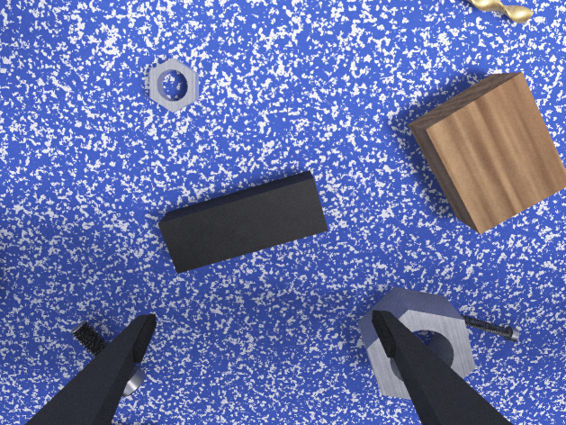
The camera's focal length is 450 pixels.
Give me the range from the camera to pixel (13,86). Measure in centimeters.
Close to 16.3cm.
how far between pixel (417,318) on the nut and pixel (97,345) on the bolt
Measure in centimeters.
approx 12.9cm
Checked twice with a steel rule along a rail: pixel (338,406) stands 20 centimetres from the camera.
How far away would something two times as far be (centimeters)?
It works out to 40cm.
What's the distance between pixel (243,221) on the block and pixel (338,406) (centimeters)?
I get 10.1cm.
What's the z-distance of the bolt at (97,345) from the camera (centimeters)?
The camera is 17.9cm from the bolt at (97,345).
